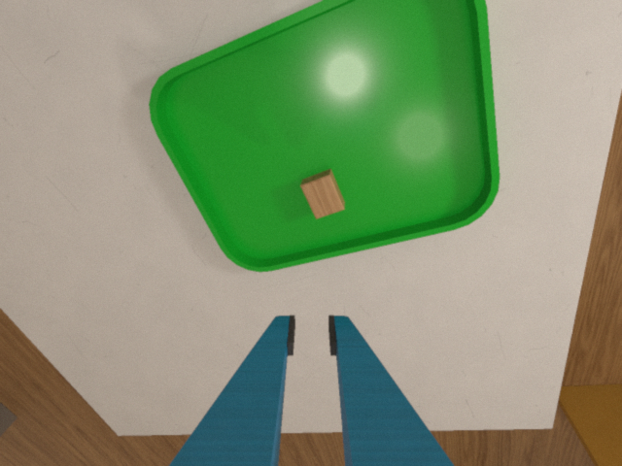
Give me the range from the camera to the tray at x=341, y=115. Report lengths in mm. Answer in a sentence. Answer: Along the camera's viewing axis, the tray at x=341, y=115 is 245 mm out.
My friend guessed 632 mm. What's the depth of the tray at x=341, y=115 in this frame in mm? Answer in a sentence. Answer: The z-distance from the camera to the tray at x=341, y=115 is 245 mm.
